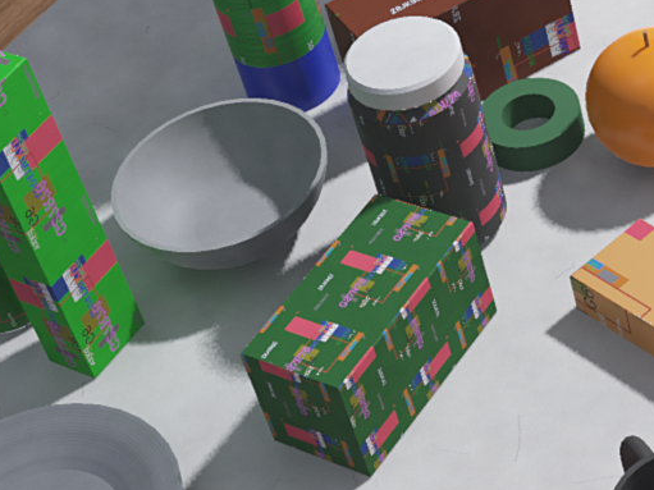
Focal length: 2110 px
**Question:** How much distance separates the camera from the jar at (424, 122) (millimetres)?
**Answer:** The camera is separated from the jar at (424, 122) by 1101 mm.

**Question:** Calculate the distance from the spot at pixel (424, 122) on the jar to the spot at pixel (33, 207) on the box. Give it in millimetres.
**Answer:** The Euclidean distance from the spot at pixel (424, 122) on the jar to the spot at pixel (33, 207) on the box measures 207 mm.

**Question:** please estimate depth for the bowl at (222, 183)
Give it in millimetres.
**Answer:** In camera coordinates, the bowl at (222, 183) has a depth of 1260 mm.

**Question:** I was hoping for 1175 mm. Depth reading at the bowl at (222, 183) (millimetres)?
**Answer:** The depth of the bowl at (222, 183) is 1260 mm.

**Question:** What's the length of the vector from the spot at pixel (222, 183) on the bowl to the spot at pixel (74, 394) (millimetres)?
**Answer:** The Euclidean distance from the spot at pixel (222, 183) on the bowl to the spot at pixel (74, 394) measures 167 mm.

